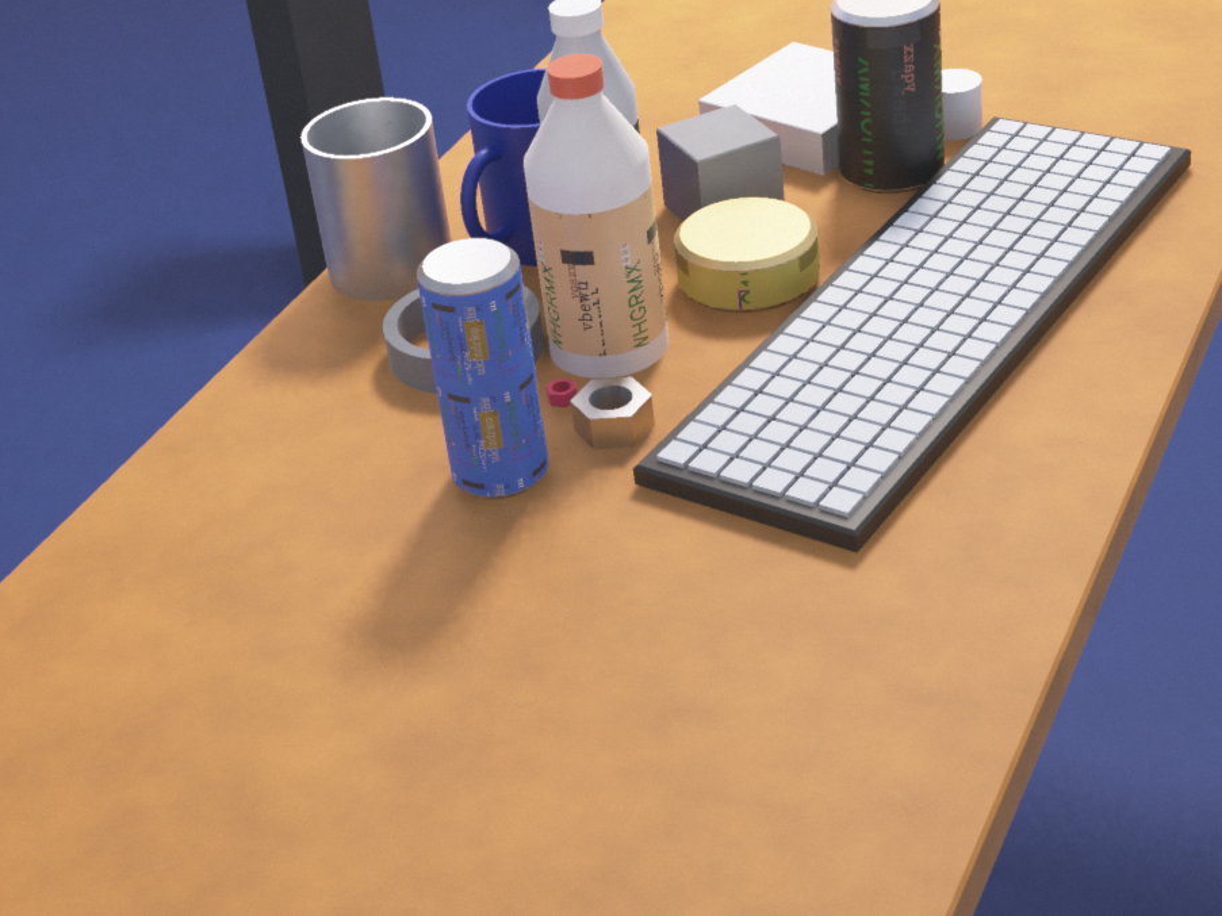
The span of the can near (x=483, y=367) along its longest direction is 14 cm.
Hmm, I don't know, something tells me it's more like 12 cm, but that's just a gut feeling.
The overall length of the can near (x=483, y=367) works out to 14 cm.
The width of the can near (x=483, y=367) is 5 cm.
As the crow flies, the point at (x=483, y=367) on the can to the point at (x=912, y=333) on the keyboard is 26 cm.
